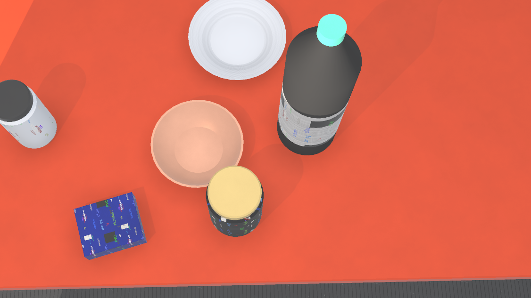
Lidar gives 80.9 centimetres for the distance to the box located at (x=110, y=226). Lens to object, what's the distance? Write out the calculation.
Depth: about 80.9 cm (your figure)
No estimate is needed, so the answer is 80.9 cm.
